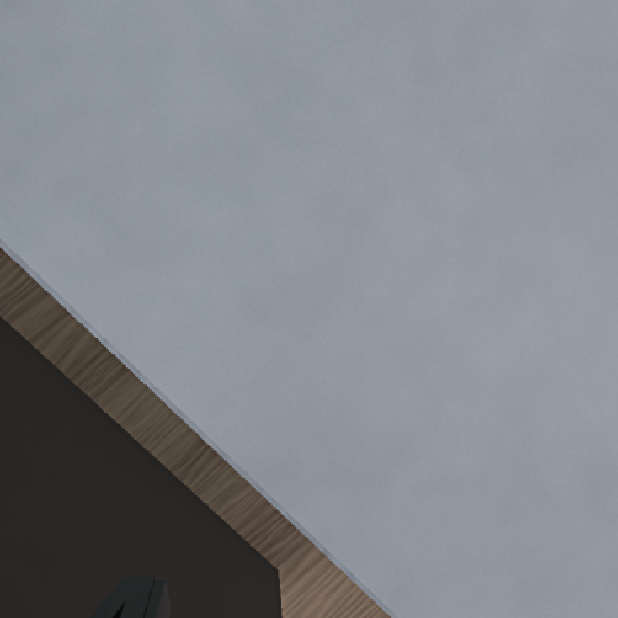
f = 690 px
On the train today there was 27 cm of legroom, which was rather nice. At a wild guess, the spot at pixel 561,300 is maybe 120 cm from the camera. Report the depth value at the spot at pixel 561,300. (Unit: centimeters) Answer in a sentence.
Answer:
The depth of the spot at pixel 561,300 is 16.7 cm.
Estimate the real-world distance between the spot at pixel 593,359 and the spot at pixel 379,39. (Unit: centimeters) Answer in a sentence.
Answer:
Between the spot at pixel 593,359 and the spot at pixel 379,39, the distance is 9.3 cm.
